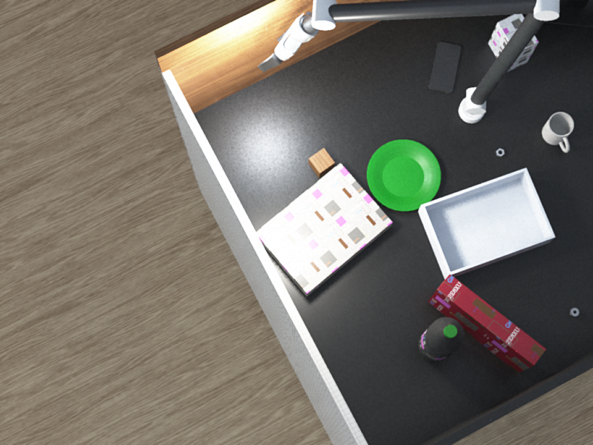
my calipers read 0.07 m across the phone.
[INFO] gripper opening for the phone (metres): 0.07
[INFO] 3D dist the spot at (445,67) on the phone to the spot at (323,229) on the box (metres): 0.59
